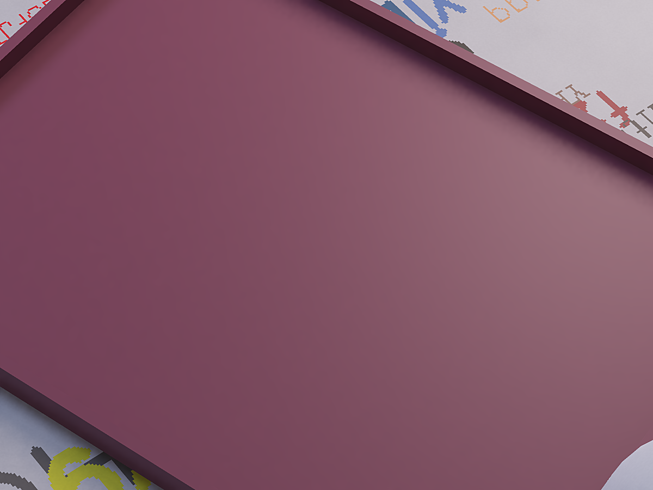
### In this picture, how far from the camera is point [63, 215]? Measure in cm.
about 66 cm

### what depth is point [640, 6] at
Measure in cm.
about 72.2 cm

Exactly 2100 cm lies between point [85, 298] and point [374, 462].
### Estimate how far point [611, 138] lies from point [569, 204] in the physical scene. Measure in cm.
about 2.5 cm

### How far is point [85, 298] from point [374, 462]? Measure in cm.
That 2100 cm doesn't fit this picture. I'd estimate 9.8 cm.

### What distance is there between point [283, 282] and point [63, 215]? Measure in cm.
about 6.9 cm

